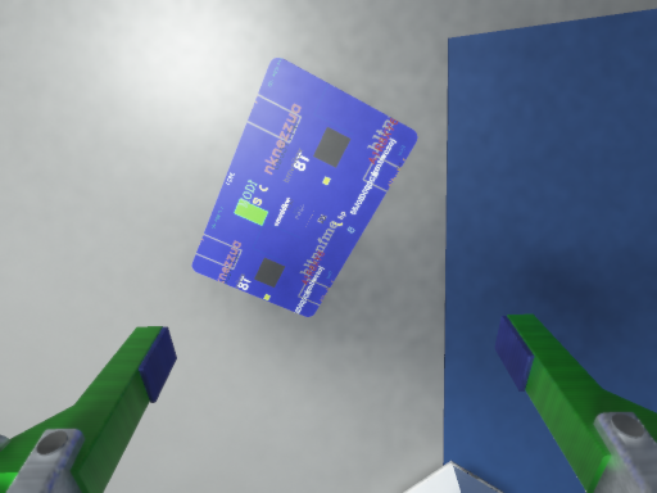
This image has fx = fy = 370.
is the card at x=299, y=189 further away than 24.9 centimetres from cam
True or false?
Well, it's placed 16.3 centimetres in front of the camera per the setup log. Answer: False.
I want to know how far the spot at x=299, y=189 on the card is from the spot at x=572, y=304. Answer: Approx. 14.8 centimetres.
